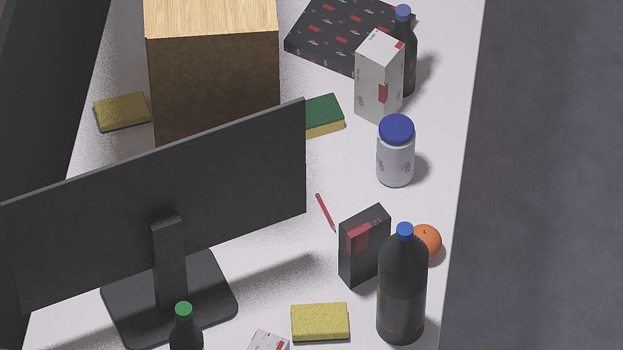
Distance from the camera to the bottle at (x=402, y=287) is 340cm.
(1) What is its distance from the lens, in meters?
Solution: 3.4 meters, as you mentioned.
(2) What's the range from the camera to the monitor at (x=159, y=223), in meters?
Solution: 3.38 meters from the camera.
